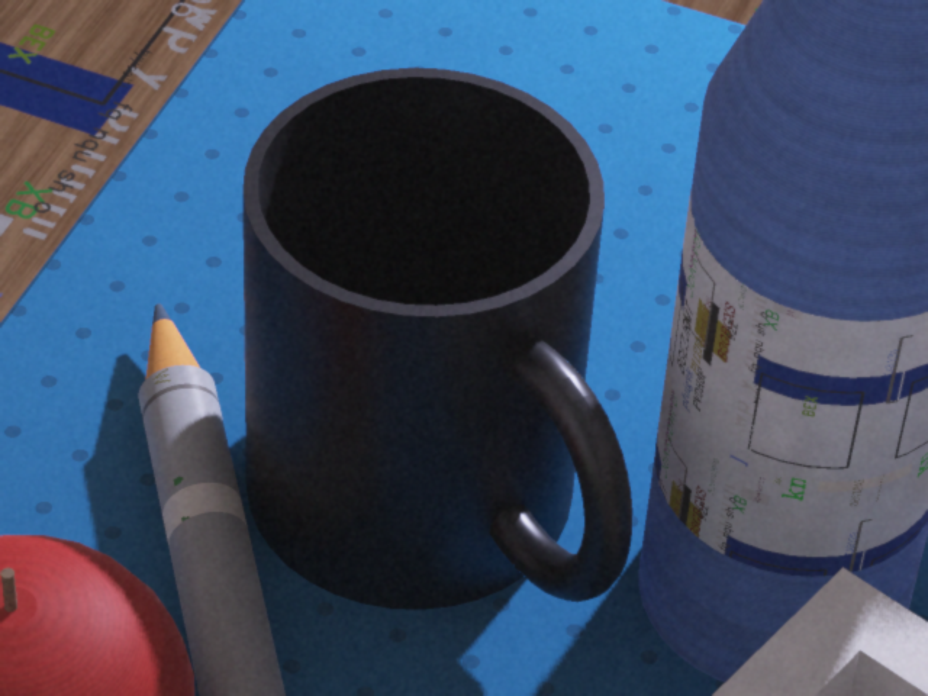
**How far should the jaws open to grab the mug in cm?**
7.3 centimeters wide.

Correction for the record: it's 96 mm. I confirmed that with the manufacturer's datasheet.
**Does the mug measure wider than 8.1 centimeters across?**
Yes

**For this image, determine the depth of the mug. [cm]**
The camera is 78.8 centimeters from the mug.

